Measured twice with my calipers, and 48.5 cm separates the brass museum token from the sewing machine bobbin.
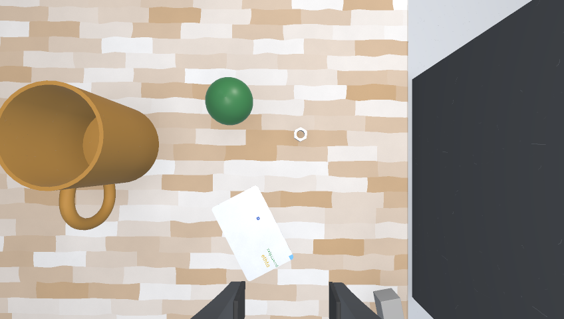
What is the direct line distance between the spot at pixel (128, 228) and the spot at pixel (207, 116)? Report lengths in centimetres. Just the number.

14.3

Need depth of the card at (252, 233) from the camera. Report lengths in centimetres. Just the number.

30.1

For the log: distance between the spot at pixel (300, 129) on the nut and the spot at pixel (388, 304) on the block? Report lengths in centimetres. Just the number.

19

